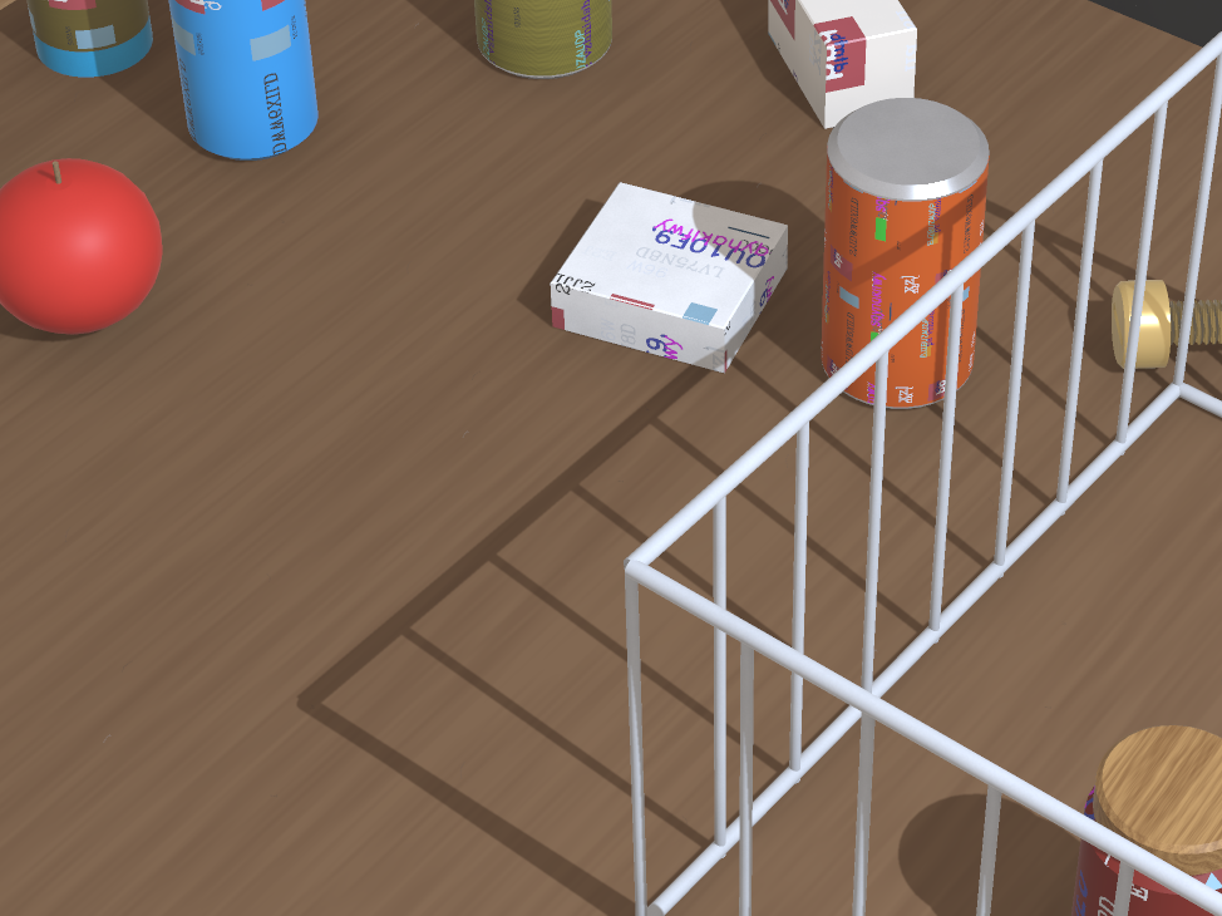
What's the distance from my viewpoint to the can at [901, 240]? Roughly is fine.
122 centimetres.
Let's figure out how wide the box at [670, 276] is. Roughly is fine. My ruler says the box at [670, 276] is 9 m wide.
Roughly 9 centimetres. The 9 m figure must have the wrong number or unit.
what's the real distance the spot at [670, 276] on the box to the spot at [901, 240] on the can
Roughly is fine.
13 centimetres.
